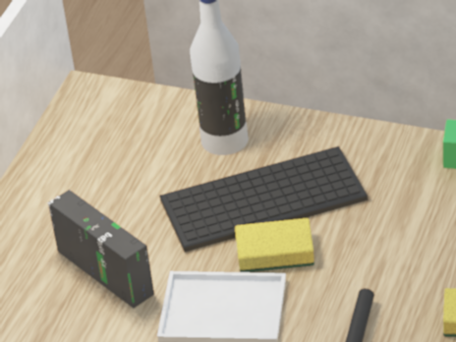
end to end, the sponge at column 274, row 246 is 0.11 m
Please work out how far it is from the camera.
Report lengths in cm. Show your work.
Physical span: about 11.0 cm (given)
Endpoints: (237, 249), (312, 241)
Span in the image = sqrt((312 - 237)^2 + (249 - 241)^2) = 75 px
Focal length: about 1950 px
Depth = focal length * physical span / span in the image = 1950 * 11.0 / 75 = 286.0 cm
